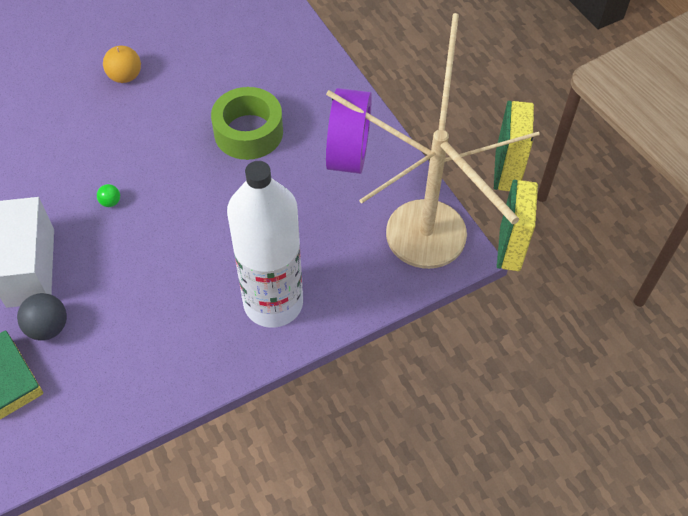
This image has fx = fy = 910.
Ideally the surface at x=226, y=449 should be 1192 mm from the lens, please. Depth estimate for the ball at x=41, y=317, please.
Close to 1247 mm.
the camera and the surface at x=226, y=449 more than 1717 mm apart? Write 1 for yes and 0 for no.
1
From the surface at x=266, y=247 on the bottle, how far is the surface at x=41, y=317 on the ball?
Roughly 353 mm in a straight line.
